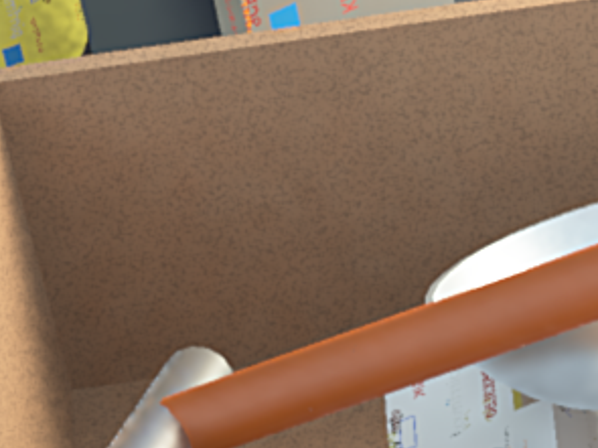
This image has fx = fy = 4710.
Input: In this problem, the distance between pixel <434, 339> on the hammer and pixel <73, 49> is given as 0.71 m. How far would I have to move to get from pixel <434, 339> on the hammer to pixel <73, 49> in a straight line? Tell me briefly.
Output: Straight line: 0.71 m.
